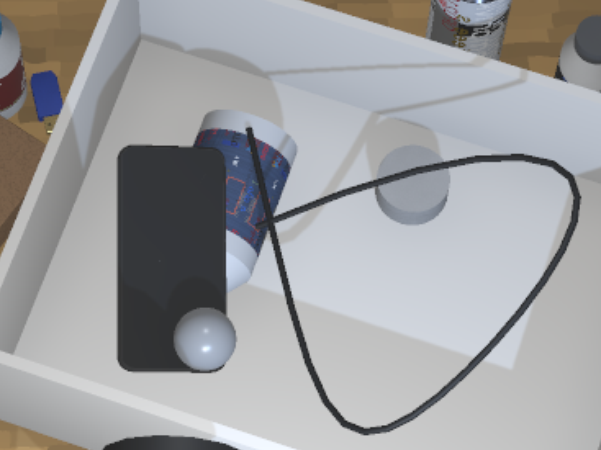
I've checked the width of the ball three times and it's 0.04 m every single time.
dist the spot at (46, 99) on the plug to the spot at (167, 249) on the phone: 0.19 m.
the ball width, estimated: 0.04 m.
